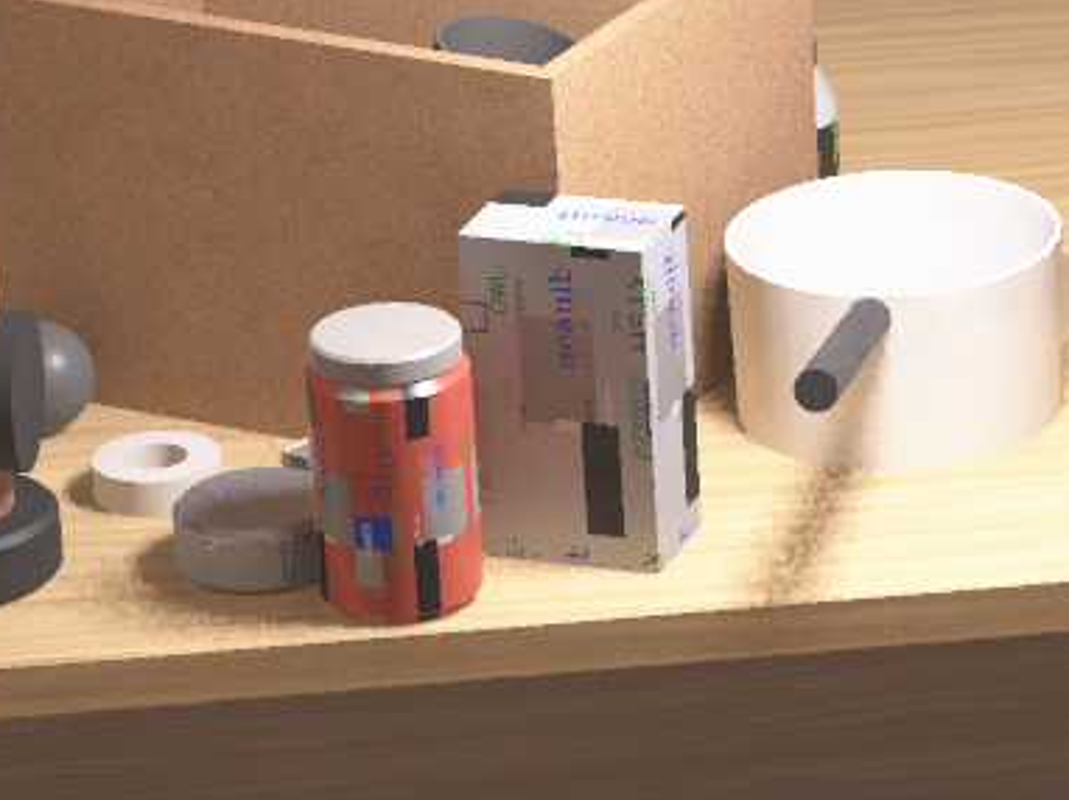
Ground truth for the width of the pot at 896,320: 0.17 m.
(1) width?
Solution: 0.17 m
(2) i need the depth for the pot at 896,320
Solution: 4.3 m
